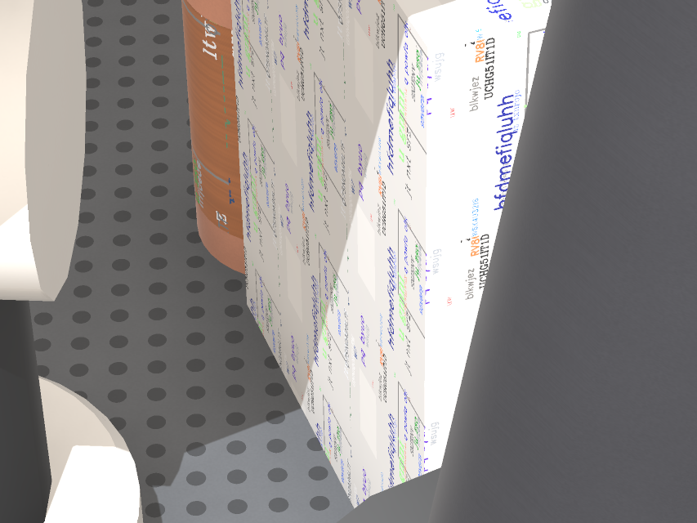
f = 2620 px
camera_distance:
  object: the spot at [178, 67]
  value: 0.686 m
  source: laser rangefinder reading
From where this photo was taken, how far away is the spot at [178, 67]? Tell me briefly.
0.686 m from the camera.

